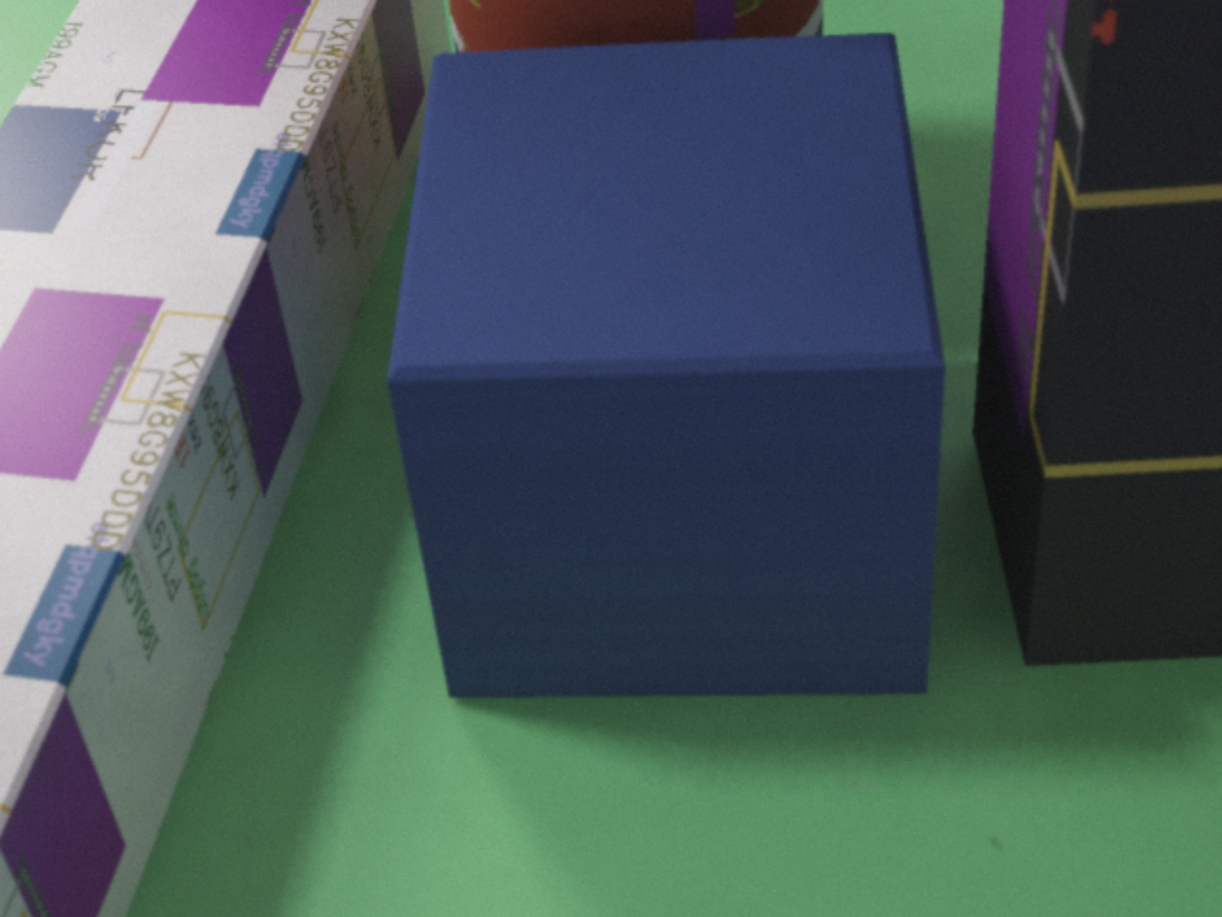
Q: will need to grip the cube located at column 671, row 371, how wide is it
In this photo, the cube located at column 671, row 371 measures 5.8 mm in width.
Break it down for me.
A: 5.8 mm can't be right, so I'll go by the picture.
Distance from the camera ≈ 21.1 cm
Endpoints: (388, 373), (943, 362)
Size in the image = sqrt((943 - 388)^2 + (373 - 362)^2) = 555 px
Focal length ≈ 2020 px
Real size = distance from the camera * size in the image / focal length = 21.1 * 555 / 2020 = 5.8 cm
